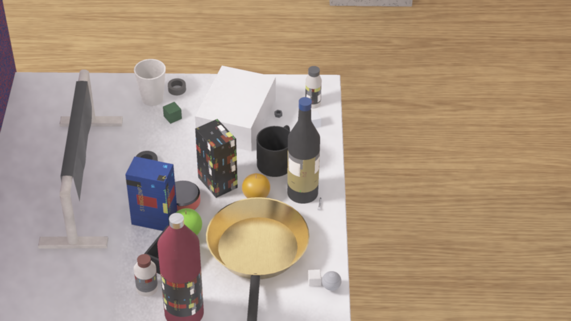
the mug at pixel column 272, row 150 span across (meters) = 0.08
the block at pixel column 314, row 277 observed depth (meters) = 2.72
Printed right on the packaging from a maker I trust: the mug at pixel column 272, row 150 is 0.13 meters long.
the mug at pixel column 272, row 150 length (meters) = 0.13
